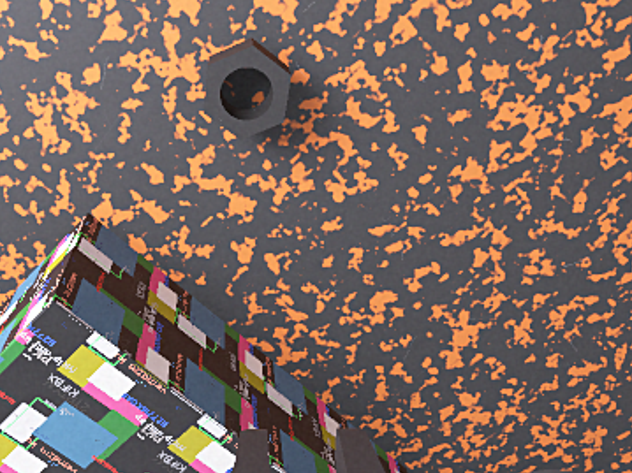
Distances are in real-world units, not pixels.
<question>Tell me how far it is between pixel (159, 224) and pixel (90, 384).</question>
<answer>0.105 metres</answer>
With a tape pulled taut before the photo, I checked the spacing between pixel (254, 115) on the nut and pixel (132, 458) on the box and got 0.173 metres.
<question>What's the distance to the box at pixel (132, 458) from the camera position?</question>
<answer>0.34 metres.</answer>
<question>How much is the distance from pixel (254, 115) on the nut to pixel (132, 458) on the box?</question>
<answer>Straight line: 0.173 metres.</answer>
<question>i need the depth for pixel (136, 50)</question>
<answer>0.356 metres from the camera.</answer>
